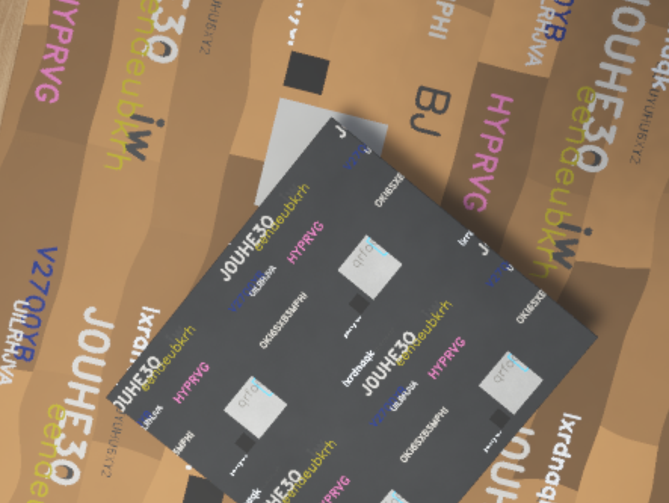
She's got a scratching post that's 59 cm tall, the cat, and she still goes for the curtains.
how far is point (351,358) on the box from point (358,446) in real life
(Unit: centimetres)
5.7 cm

